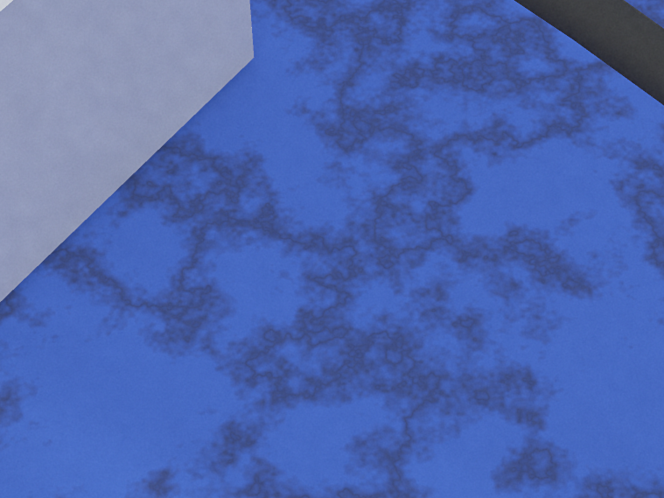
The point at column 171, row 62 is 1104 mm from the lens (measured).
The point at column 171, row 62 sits 1104 mm from the camera.
